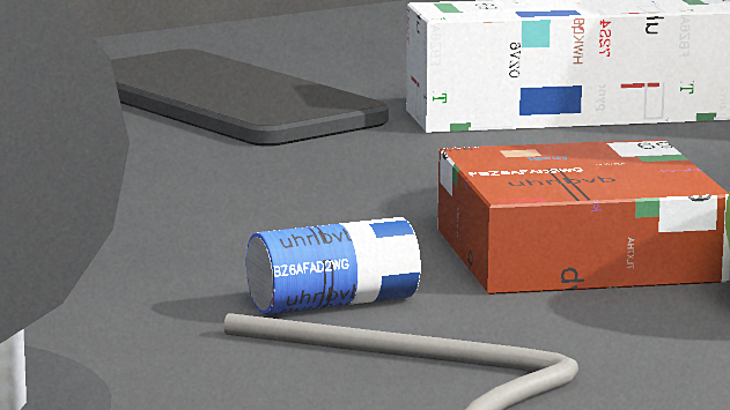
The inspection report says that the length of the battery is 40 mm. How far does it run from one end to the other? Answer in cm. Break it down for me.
Real size = 4.0 cm (your figure)
There's nothing to calculate: the length is 4.0 cm.
